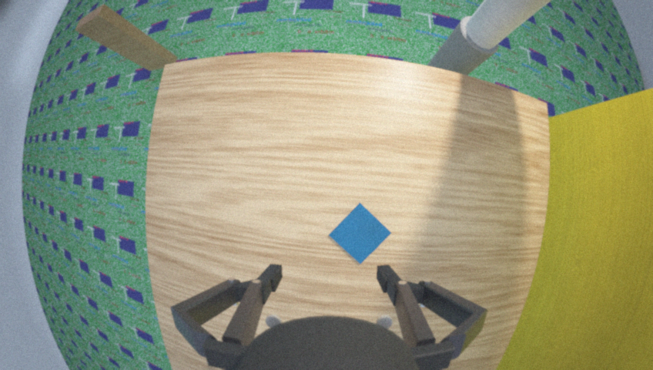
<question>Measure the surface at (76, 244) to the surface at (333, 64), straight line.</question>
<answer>Straight line: 247.2 cm.</answer>
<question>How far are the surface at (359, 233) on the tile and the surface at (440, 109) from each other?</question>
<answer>23.9 cm or so.</answer>
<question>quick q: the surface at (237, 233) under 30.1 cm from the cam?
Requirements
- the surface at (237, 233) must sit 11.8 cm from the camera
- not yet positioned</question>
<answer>no</answer>
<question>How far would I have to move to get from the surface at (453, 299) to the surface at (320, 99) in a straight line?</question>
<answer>roughly 32.8 cm</answer>
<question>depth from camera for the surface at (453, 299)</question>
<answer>About 9.6 cm.</answer>
